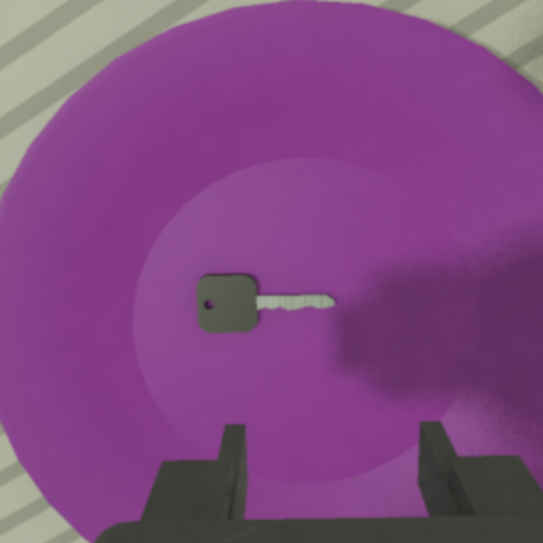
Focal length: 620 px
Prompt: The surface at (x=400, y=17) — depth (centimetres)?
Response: Approx. 19.6 centimeters

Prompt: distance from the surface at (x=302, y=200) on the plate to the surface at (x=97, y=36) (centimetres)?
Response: Approx. 9.3 centimeters

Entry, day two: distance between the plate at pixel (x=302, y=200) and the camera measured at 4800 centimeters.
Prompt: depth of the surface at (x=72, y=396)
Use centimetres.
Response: Approx. 24.1 centimeters

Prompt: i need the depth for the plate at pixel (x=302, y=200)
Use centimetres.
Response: Roughly 23.1 centimeters. The 4800 centimeters figure must have the wrong number or unit.

